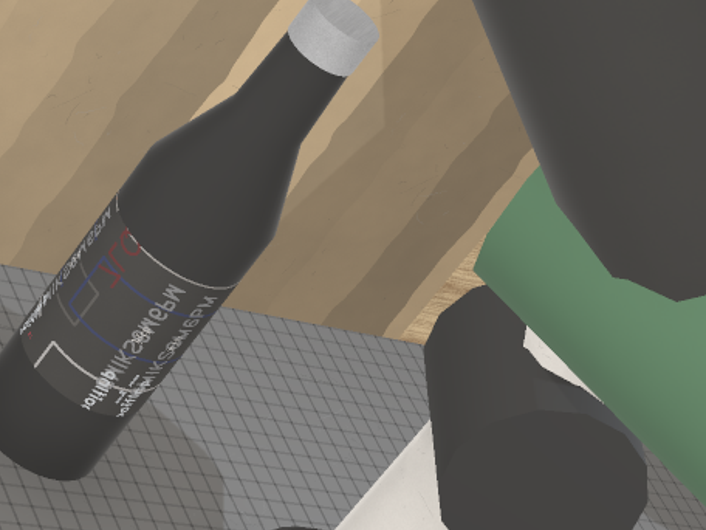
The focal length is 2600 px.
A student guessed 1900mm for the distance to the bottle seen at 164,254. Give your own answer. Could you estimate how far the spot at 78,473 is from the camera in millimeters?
About 1064mm
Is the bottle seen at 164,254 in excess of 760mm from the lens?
Yes
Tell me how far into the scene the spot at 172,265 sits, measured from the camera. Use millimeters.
About 999mm
